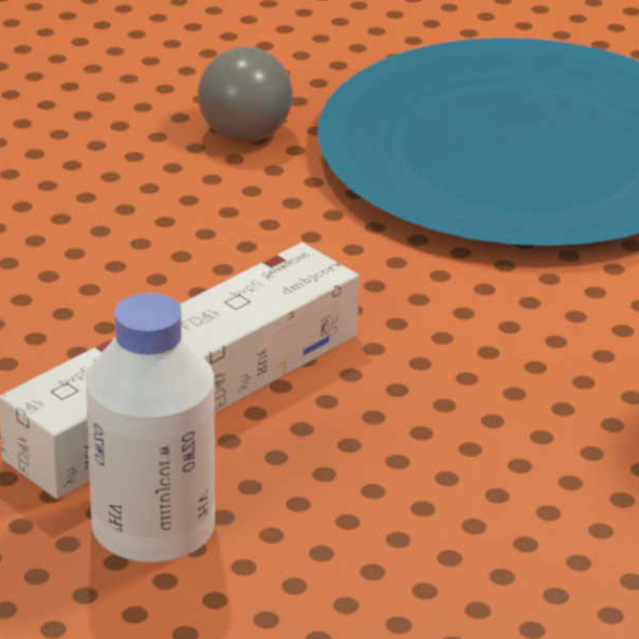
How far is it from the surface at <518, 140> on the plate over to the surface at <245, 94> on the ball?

Roughly 16.7 centimetres.

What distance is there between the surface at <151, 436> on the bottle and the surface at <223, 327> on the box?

Roughly 14.2 centimetres.

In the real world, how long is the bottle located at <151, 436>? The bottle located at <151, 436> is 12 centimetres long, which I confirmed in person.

12 centimetres.

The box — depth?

Roughly 111.9 centimetres.

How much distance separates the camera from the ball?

Roughly 129.9 centimetres.

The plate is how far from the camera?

Roughly 132.4 centimetres.

